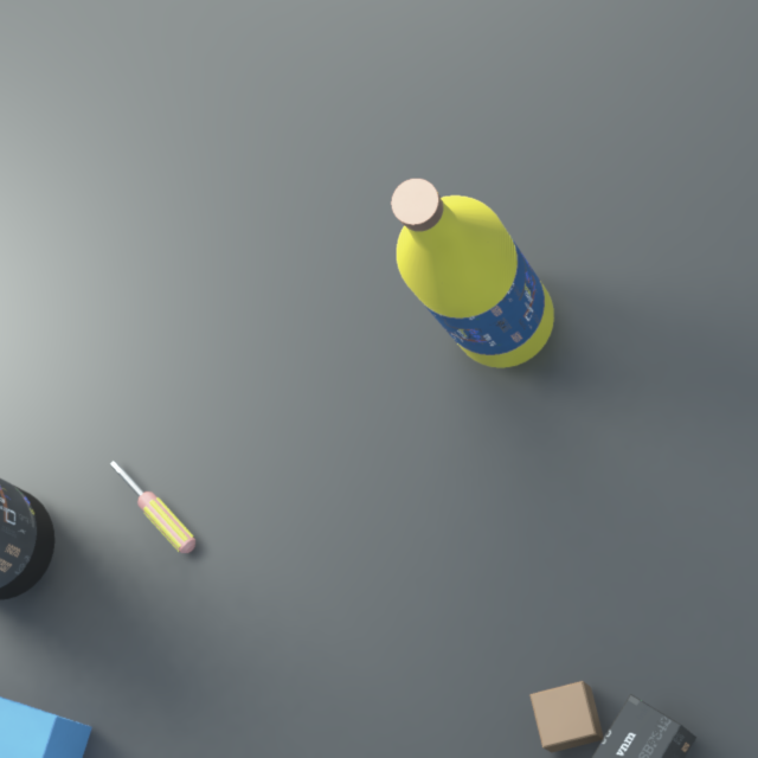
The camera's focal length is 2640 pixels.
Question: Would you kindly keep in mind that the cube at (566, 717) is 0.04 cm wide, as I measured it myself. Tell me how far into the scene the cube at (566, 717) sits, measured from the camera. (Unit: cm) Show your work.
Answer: 0.04 cm can't be right, so I'll go by the picture.
True size ≈ 4.2 cm
Edge pixels: (538, 724), (596, 709)
Apparent size = √((596 - 538)² + (724 - 709)²) = 60 px
Distance = focal length × true size / apparent size = 2640 × 4.2 / 60 = 184.8 cm
